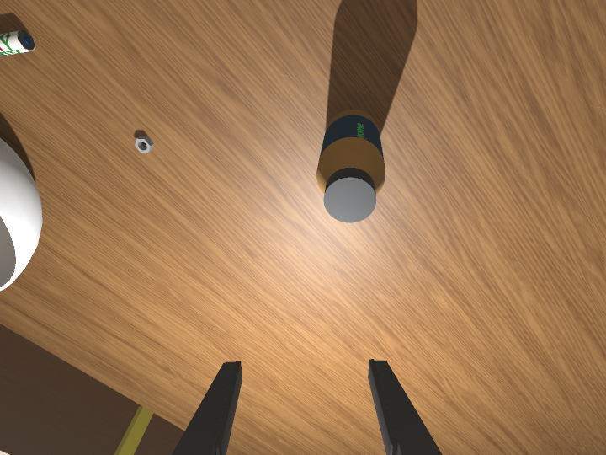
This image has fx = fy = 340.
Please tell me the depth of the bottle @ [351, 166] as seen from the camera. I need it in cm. Around 19.9 cm.
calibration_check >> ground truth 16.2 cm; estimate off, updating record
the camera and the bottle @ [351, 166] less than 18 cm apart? Yes.
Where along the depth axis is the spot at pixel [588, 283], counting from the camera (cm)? It's 27.1 cm away.
